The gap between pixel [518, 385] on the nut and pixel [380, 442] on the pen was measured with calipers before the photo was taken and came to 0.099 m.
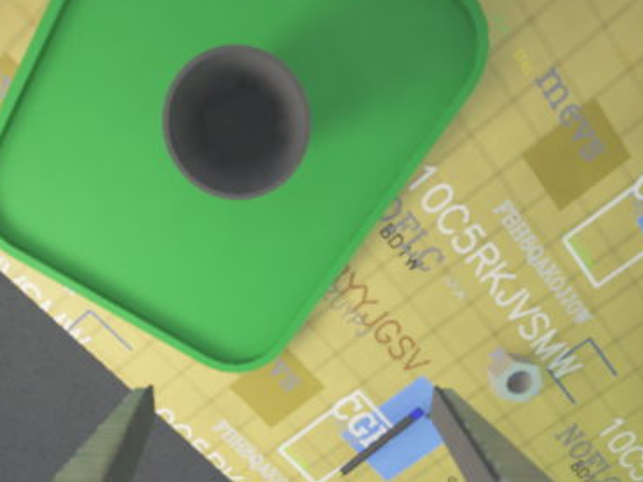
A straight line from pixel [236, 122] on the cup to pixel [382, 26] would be 0.093 m long.
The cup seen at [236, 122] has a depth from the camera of 0.258 m.
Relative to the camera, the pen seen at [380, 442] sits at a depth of 0.32 m.
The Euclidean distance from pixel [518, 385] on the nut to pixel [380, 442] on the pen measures 0.099 m.
